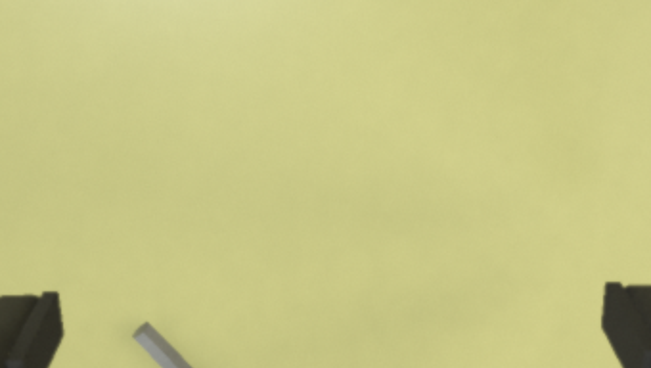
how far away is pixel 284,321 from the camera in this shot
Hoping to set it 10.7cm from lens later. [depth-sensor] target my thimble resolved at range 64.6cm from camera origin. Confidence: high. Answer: 14.4cm.
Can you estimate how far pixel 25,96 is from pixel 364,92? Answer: 4.4cm.
